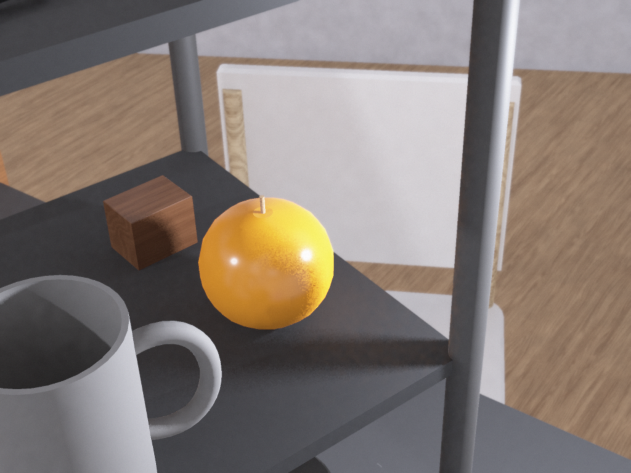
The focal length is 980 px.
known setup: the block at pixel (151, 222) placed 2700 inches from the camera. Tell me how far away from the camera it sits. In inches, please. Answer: Roughly 22.9 inches. The 2700 inches figure must have the wrong number or unit.
